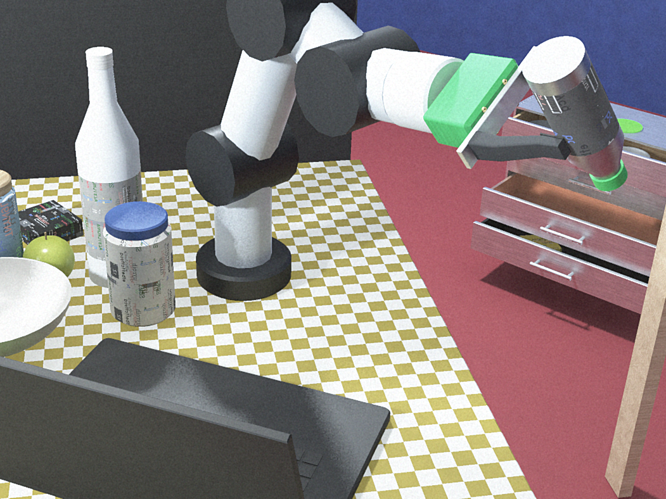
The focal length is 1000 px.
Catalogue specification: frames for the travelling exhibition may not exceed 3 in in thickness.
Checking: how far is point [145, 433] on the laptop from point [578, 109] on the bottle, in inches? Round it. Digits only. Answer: 17
